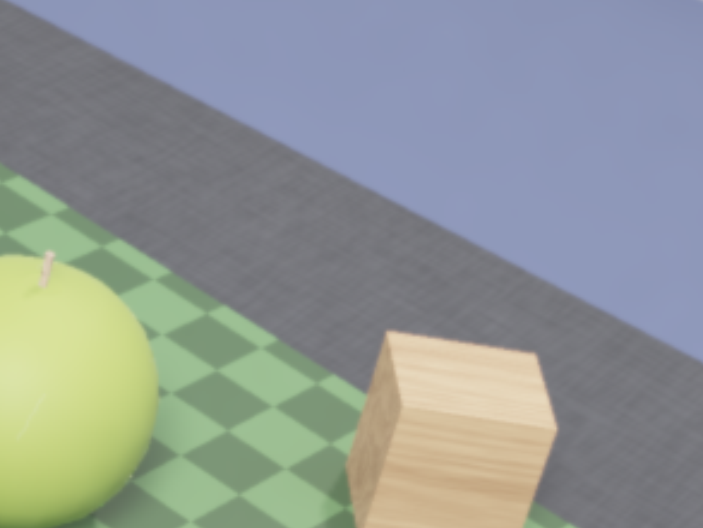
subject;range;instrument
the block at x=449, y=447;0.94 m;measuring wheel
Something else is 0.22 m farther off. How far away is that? 1.16 m
